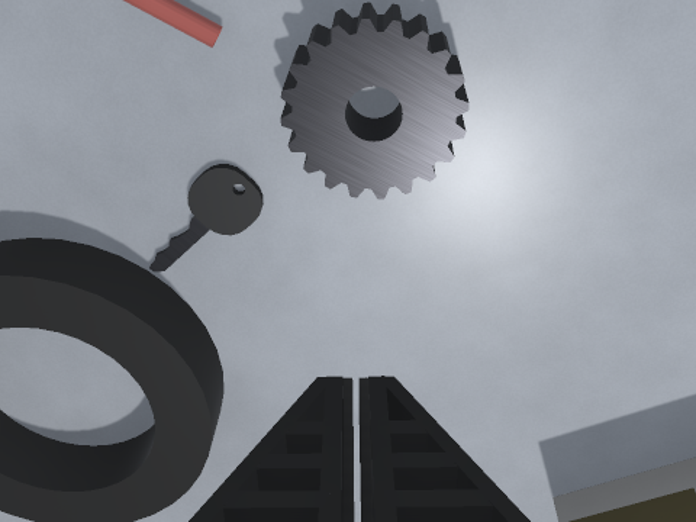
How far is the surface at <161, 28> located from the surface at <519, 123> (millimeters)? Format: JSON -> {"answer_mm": 108}
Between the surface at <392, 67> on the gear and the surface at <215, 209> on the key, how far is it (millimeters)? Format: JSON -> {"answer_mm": 77}
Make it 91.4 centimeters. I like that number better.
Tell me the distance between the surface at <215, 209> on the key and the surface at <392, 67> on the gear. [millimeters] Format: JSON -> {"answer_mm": 77}
